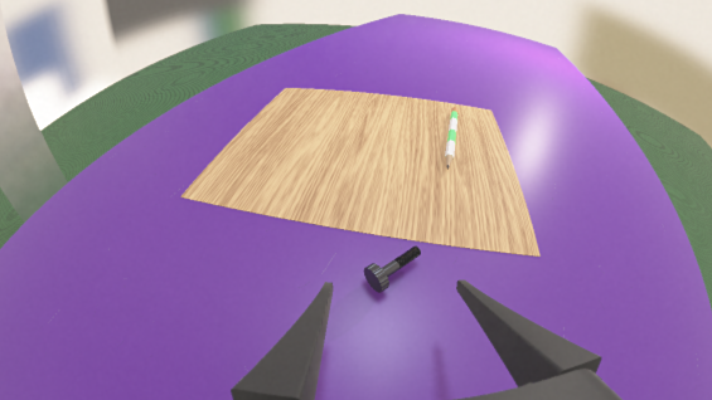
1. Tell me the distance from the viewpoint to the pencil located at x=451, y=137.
about 31.1 centimetres
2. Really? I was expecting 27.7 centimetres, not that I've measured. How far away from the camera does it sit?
about 31.1 centimetres
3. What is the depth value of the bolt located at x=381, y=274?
about 17.4 centimetres
